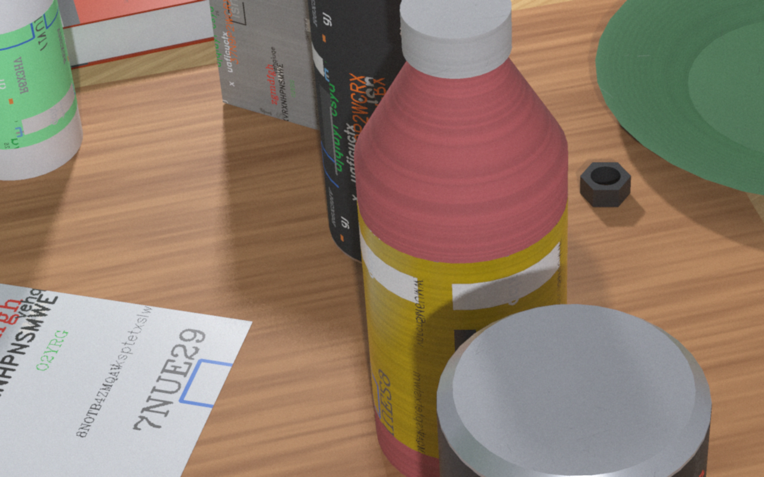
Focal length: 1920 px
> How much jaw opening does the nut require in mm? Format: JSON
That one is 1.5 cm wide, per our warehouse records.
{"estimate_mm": 15}
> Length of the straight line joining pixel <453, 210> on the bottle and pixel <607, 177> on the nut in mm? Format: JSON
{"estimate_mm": 160}
